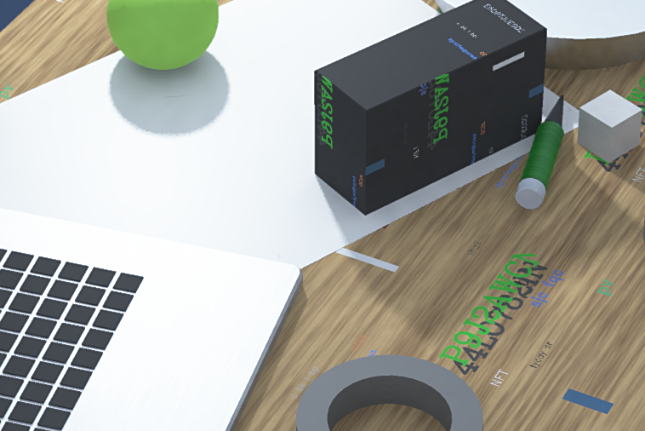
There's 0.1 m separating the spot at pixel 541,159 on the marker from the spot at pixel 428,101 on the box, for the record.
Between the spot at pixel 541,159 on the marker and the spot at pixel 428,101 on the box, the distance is 0.1 m.
